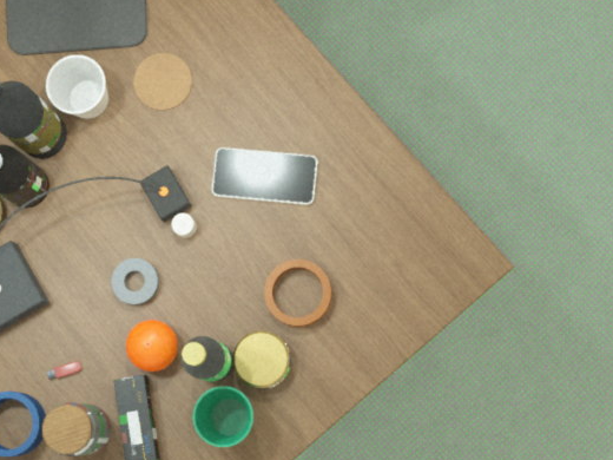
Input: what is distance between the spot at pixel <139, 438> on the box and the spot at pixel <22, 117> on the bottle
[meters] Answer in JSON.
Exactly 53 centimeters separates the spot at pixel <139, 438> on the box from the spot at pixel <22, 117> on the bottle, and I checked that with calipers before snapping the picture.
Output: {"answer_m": 0.53}
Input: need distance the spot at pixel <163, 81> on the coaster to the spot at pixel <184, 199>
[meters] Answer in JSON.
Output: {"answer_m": 0.21}
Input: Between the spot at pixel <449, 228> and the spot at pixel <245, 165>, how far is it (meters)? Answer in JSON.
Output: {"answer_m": 0.35}
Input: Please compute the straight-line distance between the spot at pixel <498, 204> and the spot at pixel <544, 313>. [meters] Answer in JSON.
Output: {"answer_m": 0.27}
